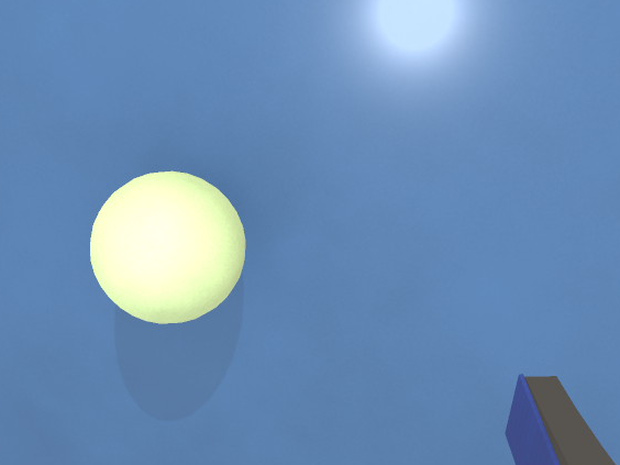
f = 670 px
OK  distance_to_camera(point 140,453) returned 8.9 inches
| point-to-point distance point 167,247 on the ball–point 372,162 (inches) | 2.2 |
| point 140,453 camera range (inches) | 8.9 |
